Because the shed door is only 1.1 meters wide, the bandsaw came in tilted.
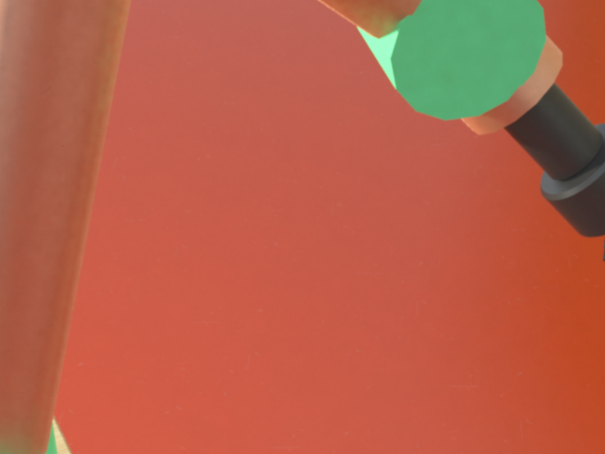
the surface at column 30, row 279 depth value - 0.646 meters
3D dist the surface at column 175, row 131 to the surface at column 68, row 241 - 2.077 meters
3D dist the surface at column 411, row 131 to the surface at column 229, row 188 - 0.431 meters
